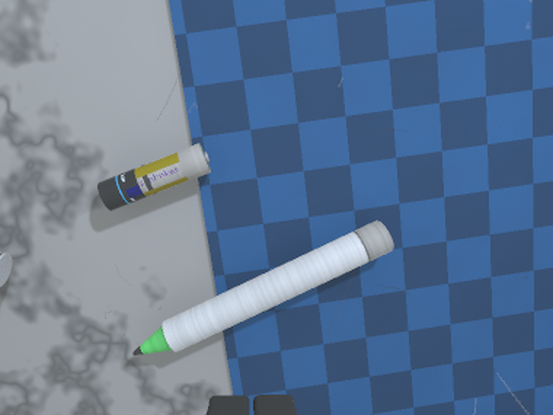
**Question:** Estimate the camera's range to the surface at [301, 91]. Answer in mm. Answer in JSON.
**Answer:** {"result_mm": 196}

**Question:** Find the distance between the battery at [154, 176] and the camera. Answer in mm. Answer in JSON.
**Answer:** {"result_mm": 179}

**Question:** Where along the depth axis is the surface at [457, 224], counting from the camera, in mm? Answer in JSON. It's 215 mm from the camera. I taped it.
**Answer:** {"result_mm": 215}

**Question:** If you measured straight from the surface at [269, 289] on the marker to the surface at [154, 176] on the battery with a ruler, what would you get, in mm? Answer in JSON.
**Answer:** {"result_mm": 74}

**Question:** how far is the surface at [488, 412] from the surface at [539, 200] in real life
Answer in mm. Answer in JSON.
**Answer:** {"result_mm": 121}

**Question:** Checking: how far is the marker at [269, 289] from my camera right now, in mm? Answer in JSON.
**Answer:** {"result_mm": 191}

